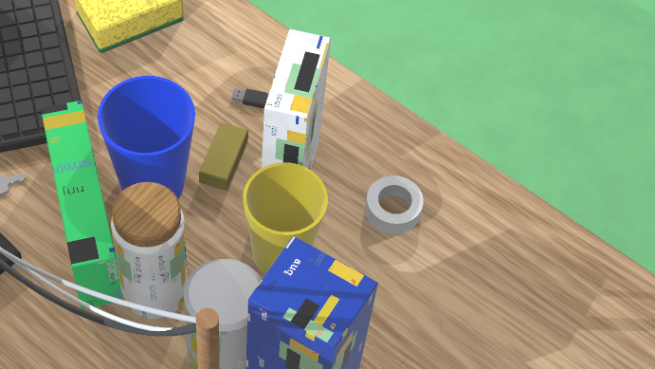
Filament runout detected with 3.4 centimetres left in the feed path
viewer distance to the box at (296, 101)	109 centimetres.
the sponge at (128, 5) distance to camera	129 centimetres.
